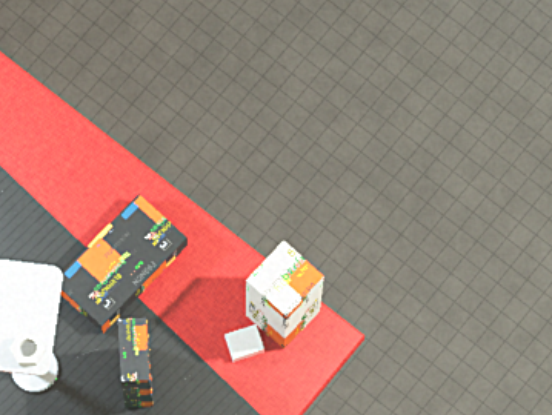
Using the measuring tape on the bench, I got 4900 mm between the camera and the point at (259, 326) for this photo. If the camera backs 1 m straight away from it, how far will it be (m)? 5.9 m
